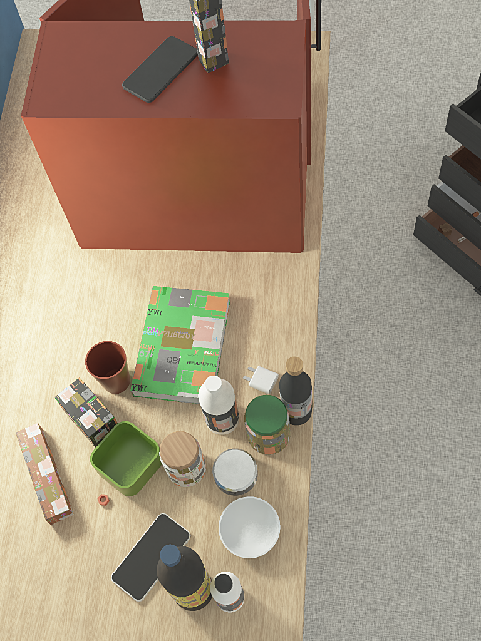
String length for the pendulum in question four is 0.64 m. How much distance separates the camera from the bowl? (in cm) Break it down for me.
True span ~ 11.2 cm
Endpoints: (227, 505), (270, 548)
Span in the image = sqrt((270 - 227)**2 + (548 - 505)**2) = 61 px
Focal length ~ 900 px
Depth = focal length * true span / span in the image = 900 * 11.2 / 61 = 165.2 cm
